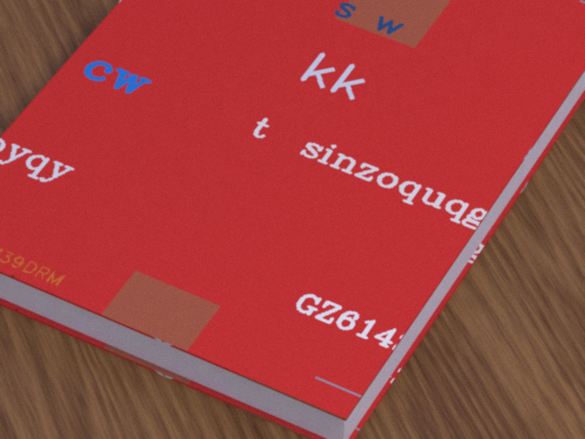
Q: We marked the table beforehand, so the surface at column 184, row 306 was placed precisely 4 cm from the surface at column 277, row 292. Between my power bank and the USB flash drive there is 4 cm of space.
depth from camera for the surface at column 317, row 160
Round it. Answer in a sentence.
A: The range from the camera to the surface at column 317, row 160 is 117 cm.
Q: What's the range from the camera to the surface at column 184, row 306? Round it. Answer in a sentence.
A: The surface at column 184, row 306 has a depth from the camera of 111 cm.
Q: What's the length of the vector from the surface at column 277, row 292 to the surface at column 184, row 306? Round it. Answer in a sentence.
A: As the crow flies, the surface at column 277, row 292 to the surface at column 184, row 306 is 4 cm.
